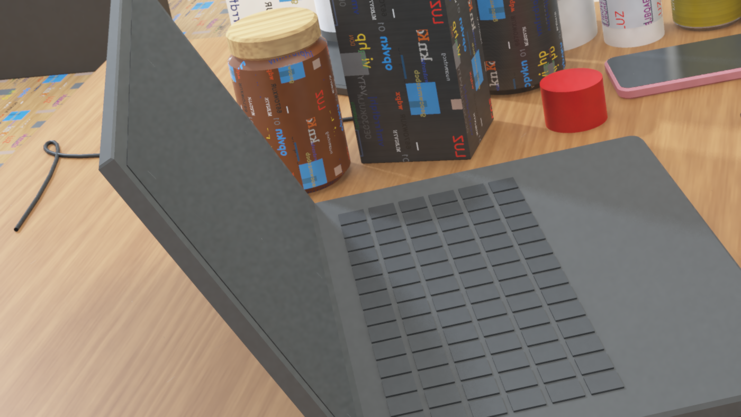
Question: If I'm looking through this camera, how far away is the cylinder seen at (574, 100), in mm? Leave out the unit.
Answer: 1093

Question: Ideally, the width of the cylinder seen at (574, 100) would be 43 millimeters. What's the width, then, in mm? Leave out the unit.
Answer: 41

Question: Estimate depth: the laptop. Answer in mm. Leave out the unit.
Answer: 940

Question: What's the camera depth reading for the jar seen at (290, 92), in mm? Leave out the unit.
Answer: 1055

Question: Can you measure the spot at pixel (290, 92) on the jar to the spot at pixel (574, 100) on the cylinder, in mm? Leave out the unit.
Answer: 189

